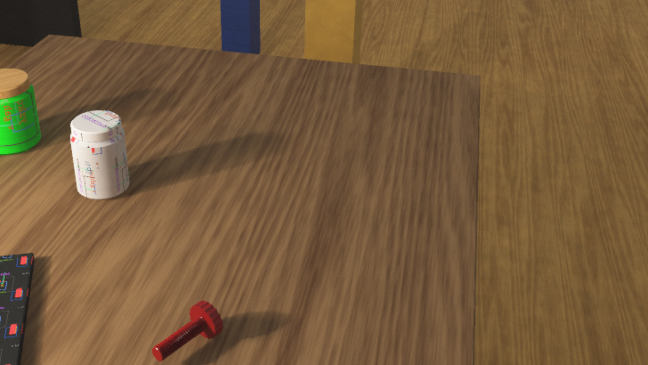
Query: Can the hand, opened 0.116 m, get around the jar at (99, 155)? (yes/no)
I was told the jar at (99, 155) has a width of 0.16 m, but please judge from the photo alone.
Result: Yes.
